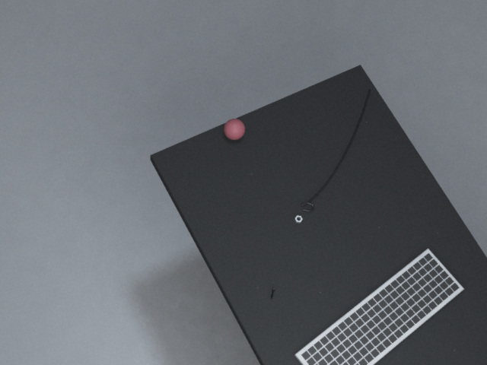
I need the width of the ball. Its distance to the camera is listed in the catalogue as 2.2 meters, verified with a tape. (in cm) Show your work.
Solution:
Distance from the camera = 220.0 cm (your figure)
Endpoints: (227, 122), (241, 136)
Size in pixels = sqrt((241 - 227)^2 + (136 - 122)^2) = 20 px
Focal length ≈ 880 px
Real size = distance from the camera * size in pixels / focal length = 220.0 * 20 / 880 = 5.0 cm
